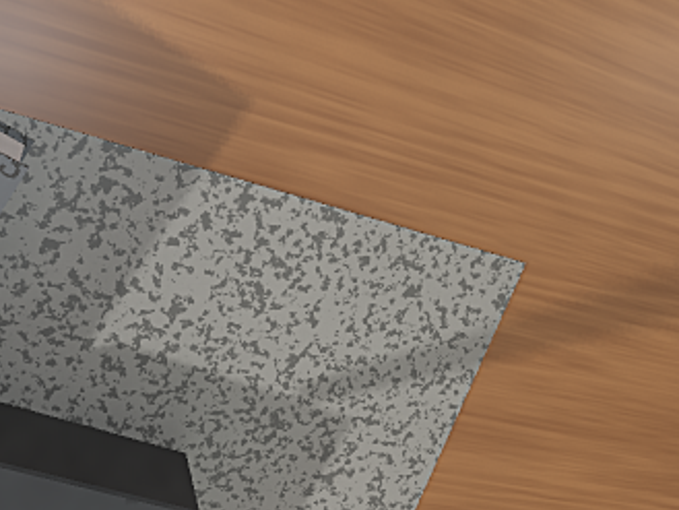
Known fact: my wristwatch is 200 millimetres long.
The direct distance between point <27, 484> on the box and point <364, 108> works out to 125 millimetres.
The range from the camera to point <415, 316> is 225 millimetres.
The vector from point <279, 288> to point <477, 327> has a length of 66 millimetres.
